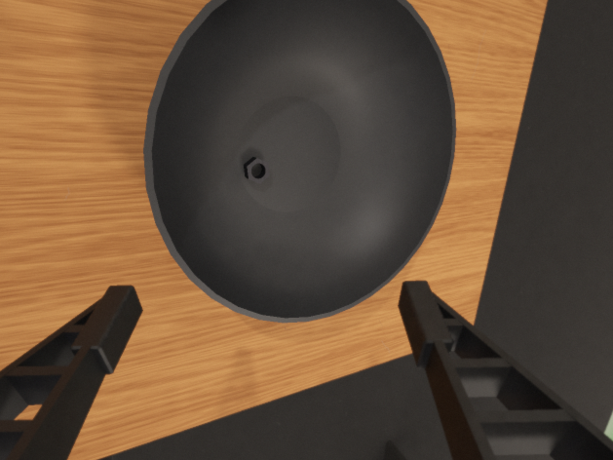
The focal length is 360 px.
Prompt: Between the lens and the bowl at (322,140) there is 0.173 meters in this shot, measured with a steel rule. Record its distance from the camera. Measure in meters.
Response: 0.173 meters

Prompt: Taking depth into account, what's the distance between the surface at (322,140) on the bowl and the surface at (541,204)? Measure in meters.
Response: 1.768 meters

